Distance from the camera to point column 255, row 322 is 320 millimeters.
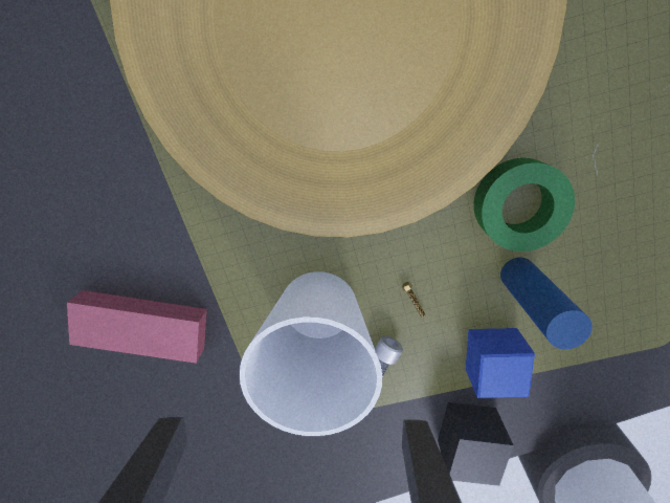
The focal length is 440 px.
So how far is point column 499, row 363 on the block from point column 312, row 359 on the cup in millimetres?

About 123 millimeters.

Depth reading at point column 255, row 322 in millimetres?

320 millimeters.

